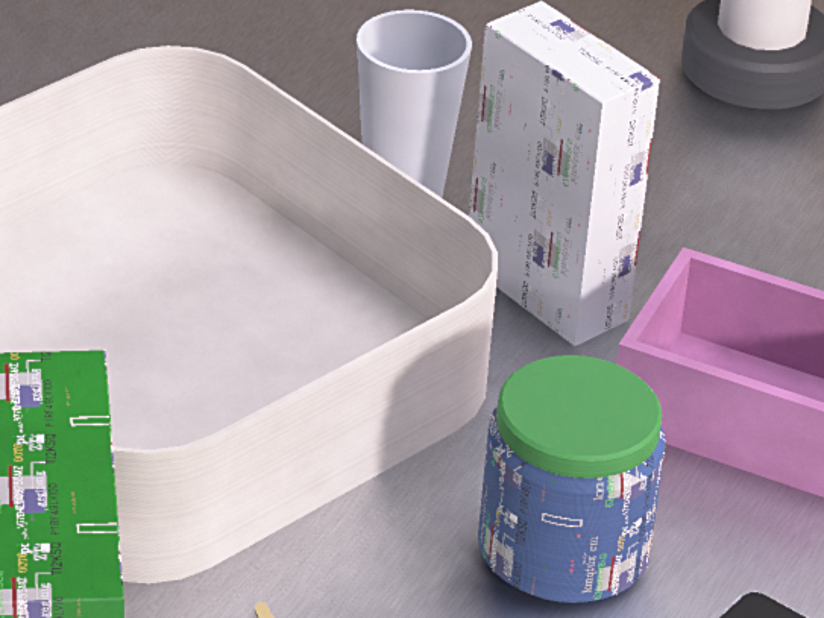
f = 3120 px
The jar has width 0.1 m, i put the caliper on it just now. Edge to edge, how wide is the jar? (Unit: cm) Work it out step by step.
Real size = 10.0 cm (given)
Answer: 10.0 cm
